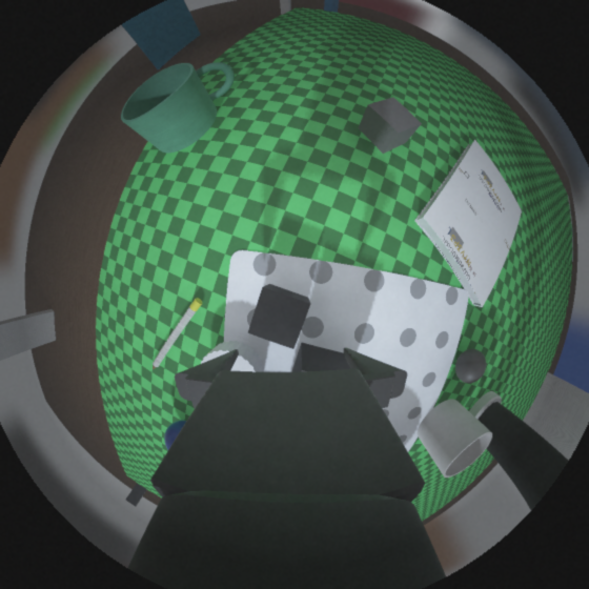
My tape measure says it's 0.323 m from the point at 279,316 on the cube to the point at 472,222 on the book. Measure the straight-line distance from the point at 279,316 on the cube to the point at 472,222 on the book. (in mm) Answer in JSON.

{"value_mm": 323}

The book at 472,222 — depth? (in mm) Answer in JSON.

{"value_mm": 208}

